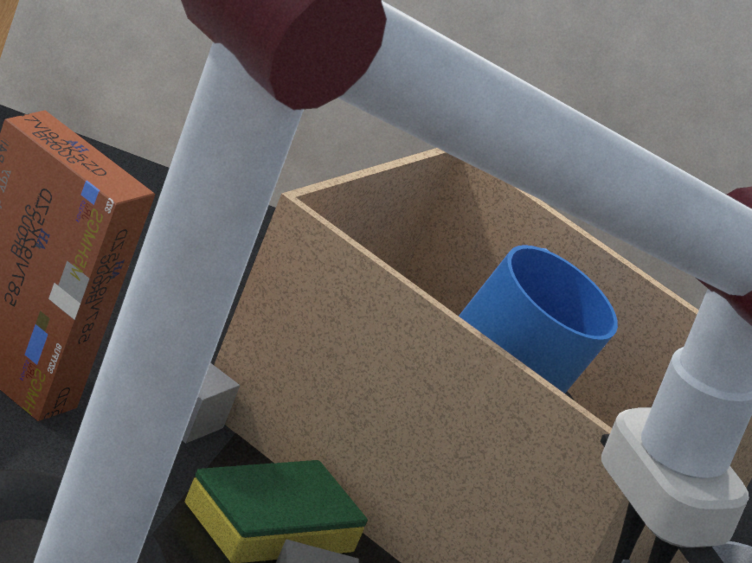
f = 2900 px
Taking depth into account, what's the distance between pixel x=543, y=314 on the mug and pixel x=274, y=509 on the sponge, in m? around 0.21 meters
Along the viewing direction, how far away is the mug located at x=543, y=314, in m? around 1.81 meters
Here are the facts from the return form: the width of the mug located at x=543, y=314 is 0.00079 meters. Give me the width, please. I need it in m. I think there's been a mix-up: it looks like 0.08 meters, not 0.00079 meters.
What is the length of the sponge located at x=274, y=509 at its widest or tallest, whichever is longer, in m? around 0.1 meters
